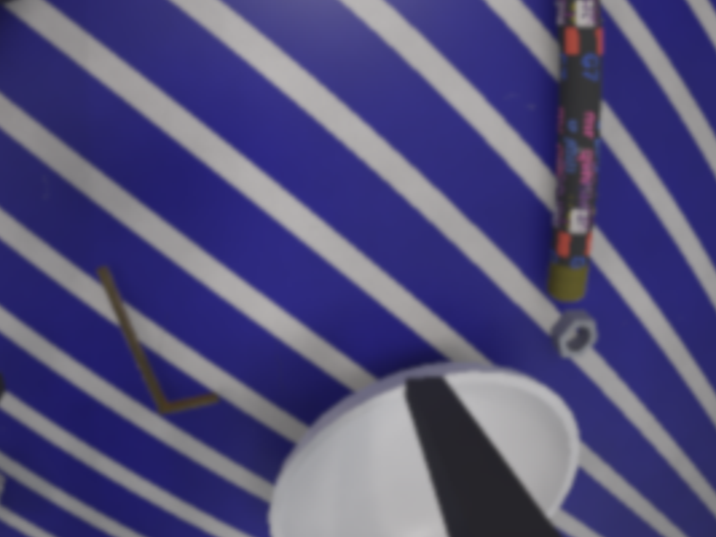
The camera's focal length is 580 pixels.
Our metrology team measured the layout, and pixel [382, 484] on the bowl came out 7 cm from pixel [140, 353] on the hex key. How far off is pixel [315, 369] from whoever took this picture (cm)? 13
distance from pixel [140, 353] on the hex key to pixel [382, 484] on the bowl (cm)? 7
